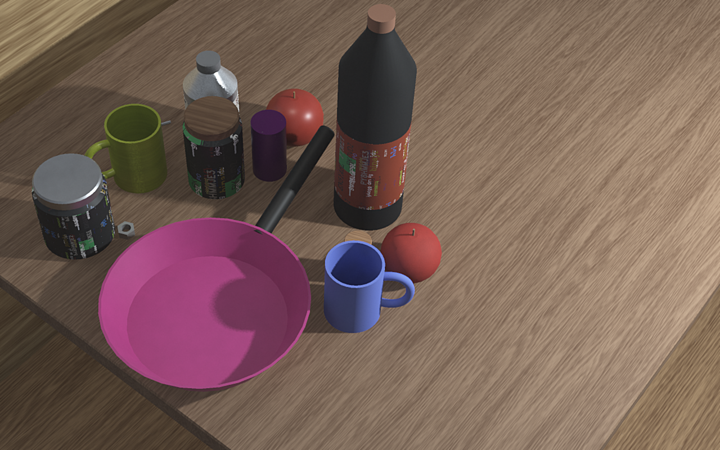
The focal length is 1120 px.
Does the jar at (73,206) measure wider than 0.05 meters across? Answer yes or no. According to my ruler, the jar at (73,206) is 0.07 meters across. yes
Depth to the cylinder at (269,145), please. 1.17 meters
